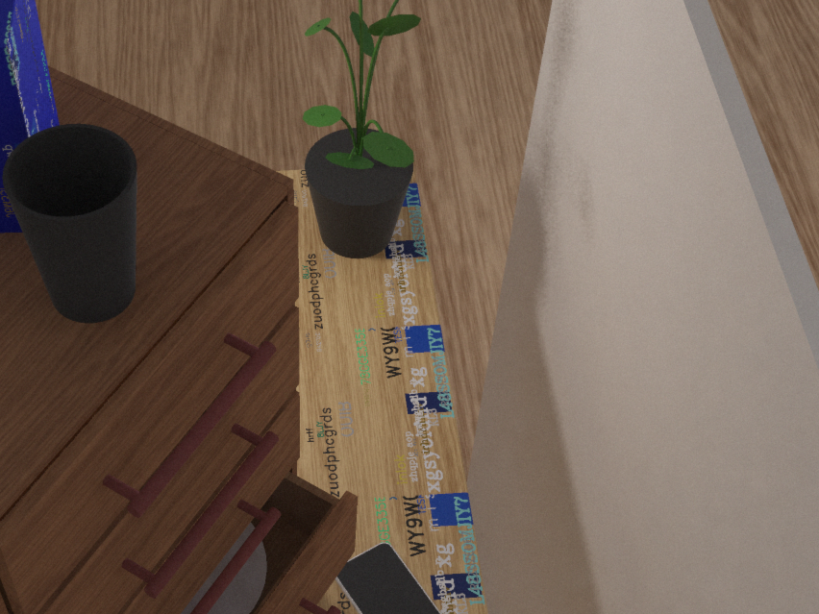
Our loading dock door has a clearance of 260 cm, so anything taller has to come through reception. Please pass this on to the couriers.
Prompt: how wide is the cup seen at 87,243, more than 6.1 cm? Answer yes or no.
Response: yes

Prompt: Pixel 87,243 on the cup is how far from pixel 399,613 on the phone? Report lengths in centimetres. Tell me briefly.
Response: Going straight from pixel 399,613 on the phone to pixel 87,243 on the cup covers 70.5 cm.

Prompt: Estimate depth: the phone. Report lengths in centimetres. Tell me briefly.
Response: The z-distance from the camera to the phone is 140.4 cm.

